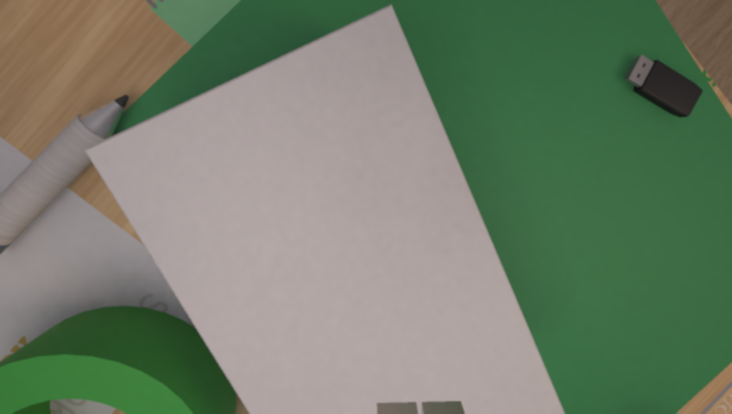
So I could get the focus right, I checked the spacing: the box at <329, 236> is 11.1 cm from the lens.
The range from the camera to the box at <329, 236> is 11.1 cm.
